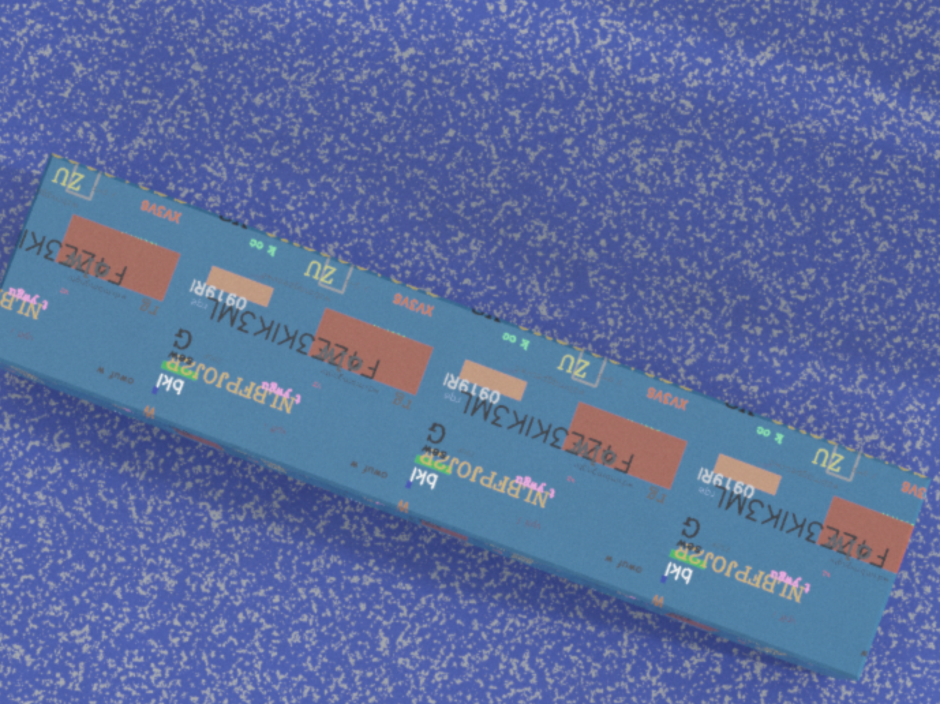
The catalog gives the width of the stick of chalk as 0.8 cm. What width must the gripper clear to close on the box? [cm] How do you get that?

Depth ≈ 57.2 cm
Edge pixels: (414, 522), (490, 316)
Size in the image = √((490 − 414)² + (522 − 316)²) = 220 px
Focal length ≈ 2790 px
Real size = depth × size in the image ÷ focal length = 57.2 × 220 ÷ 2790 = 4.5 cm
